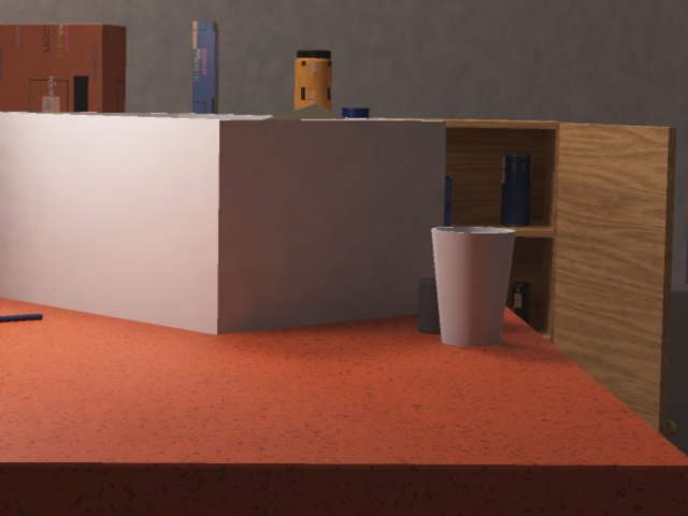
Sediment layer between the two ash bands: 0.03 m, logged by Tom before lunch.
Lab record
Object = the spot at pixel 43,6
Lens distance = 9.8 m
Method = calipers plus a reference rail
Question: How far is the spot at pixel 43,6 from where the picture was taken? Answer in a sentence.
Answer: The distance between the lens and the spot at pixel 43,6 is 9.8 m.

